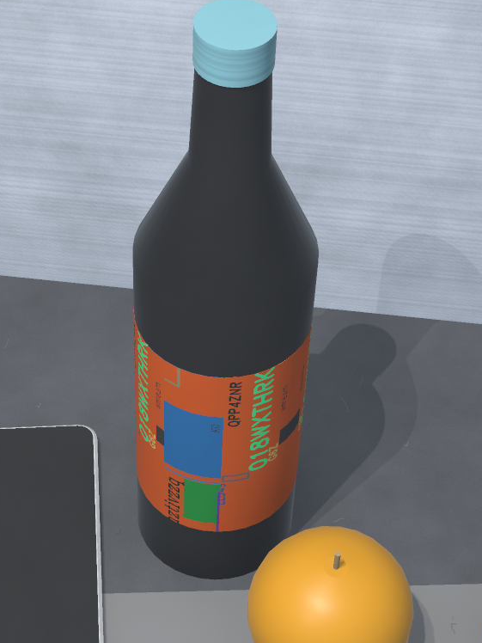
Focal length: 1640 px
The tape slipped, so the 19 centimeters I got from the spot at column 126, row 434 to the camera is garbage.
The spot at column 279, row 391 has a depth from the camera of 68.9 centimeters.
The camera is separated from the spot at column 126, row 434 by 83.7 centimeters.
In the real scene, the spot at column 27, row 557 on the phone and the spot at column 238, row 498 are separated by 11.3 centimeters, point to point.
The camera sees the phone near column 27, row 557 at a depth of 77.5 centimeters.
